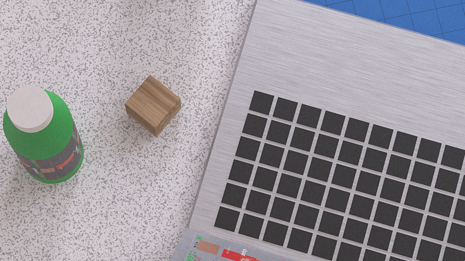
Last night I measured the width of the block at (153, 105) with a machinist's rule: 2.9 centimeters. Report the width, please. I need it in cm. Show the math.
Physical size ~ 2.9 cm (given)
No estimate is needed, so the answer is 2.9 cm.
